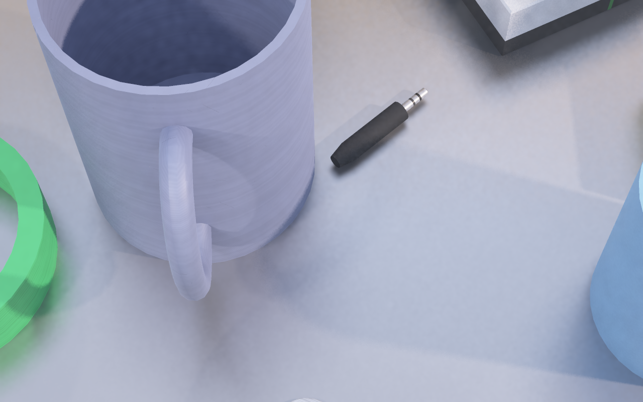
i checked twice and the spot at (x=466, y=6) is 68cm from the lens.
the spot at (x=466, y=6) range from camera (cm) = 68
